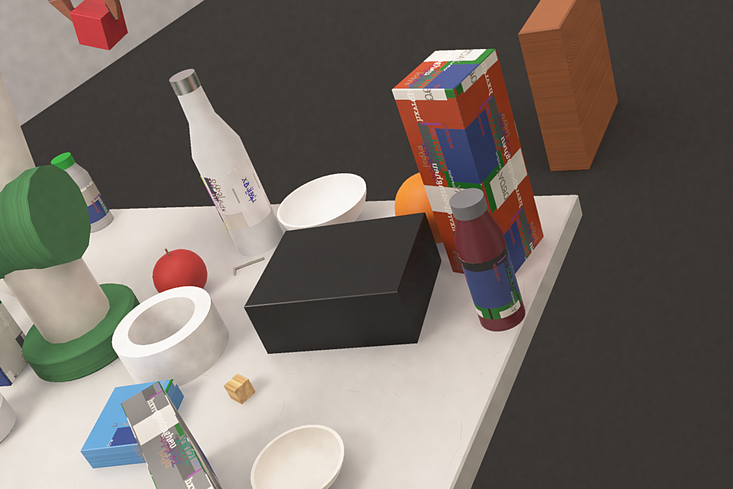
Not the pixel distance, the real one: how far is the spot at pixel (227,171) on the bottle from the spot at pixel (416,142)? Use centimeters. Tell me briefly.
Estimated: 27.6 cm.
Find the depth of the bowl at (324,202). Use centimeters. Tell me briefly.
The camera is 105.7 cm from the bowl at (324,202).
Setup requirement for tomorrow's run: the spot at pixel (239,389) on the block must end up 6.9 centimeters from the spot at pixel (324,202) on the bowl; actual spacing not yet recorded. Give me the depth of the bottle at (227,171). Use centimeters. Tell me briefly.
Maybe 96.7 cm.
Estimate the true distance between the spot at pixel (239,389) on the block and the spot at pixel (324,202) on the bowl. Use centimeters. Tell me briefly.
It comes to 32.7 cm.
